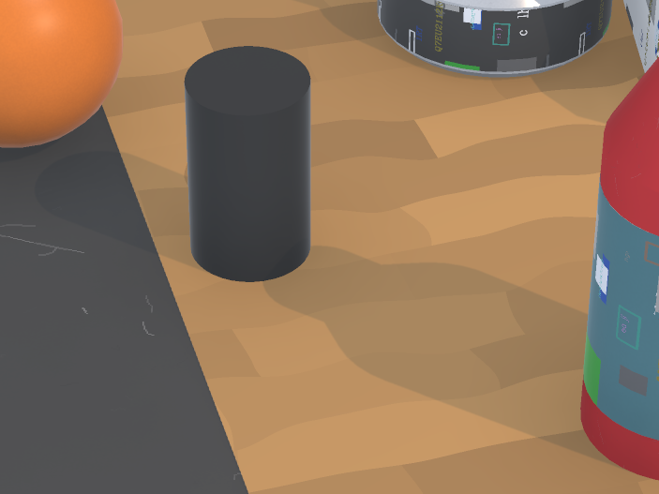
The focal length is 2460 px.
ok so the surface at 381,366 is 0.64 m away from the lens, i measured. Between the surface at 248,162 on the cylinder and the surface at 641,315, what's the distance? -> 0.12 m
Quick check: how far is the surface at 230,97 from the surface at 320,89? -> It comes to 0.1 m.
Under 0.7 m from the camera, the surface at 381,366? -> Yes.
